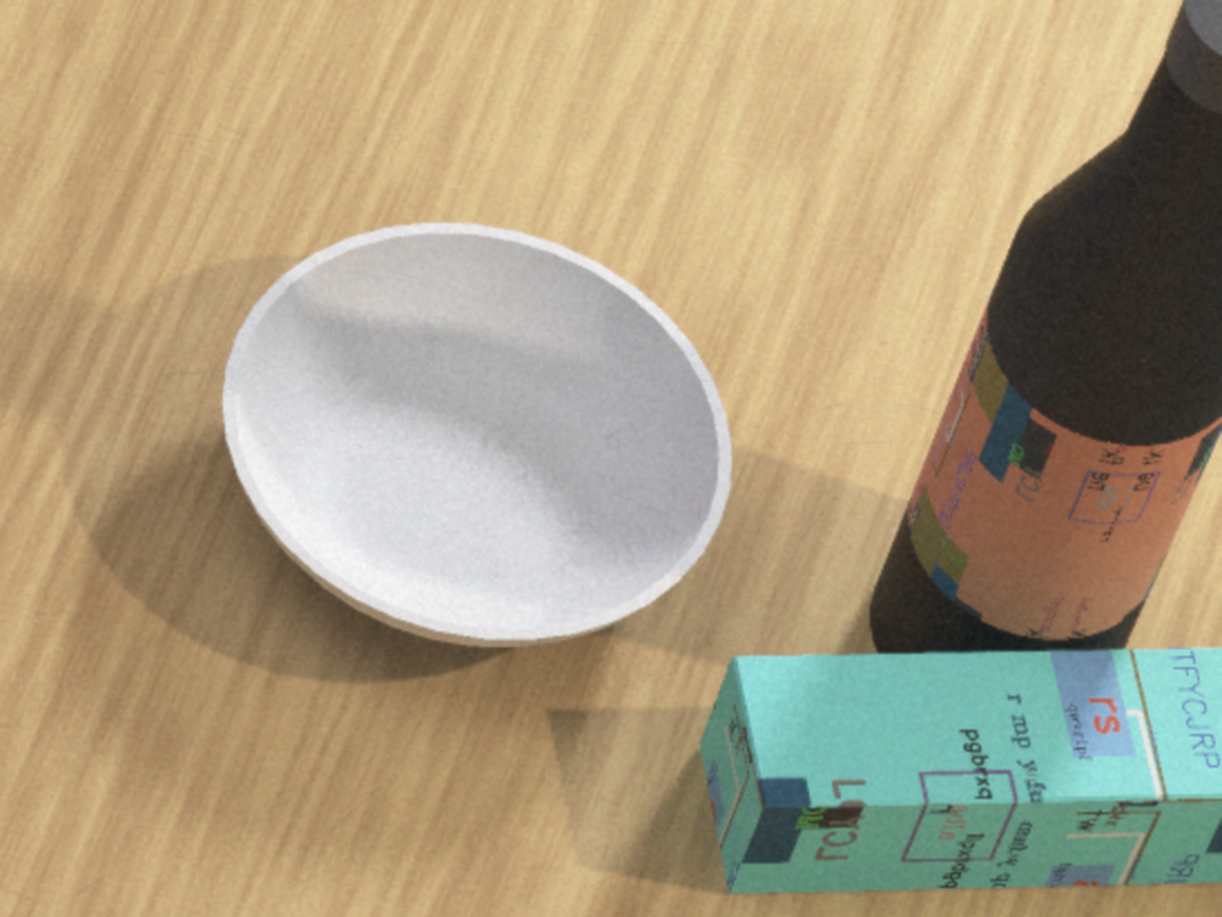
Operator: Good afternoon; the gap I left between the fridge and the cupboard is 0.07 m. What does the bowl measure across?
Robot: 0.12 m
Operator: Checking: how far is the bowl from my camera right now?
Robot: 2.05 m
